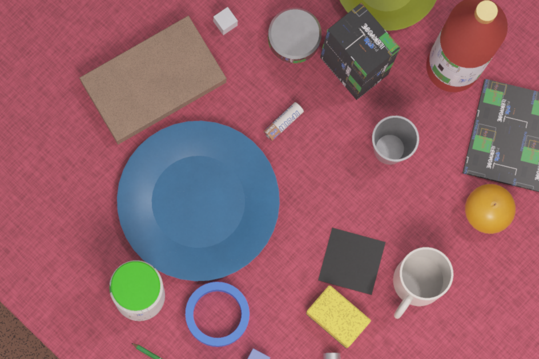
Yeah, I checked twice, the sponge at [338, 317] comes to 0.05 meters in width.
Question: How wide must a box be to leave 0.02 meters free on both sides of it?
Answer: Going by the figure you gave, it's 0.09 meters.

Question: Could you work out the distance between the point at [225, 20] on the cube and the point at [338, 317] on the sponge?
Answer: I get 0.44 meters.

